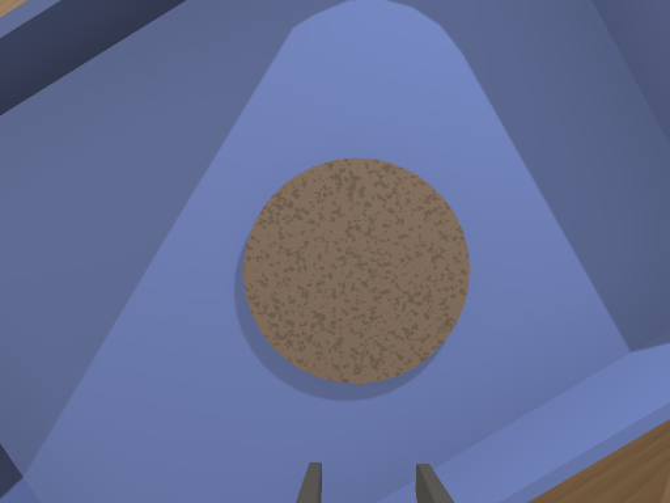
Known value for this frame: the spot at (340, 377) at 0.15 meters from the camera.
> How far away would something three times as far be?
0.45 meters
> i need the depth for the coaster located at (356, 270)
about 0.148 meters
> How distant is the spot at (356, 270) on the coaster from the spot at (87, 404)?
about 0.101 meters
